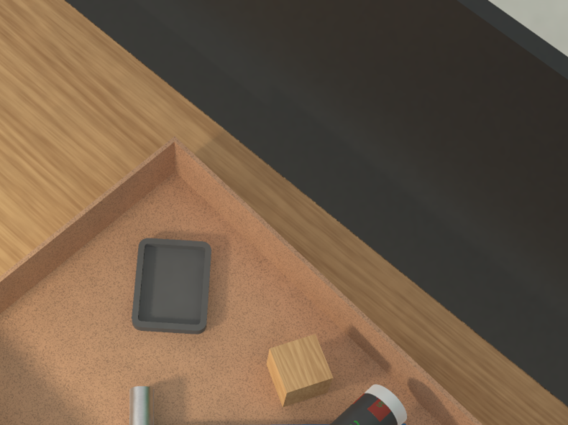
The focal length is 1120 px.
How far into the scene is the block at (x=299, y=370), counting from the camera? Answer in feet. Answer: about 4 feet
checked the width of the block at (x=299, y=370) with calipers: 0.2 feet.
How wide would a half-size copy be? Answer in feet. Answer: 0.1 feet
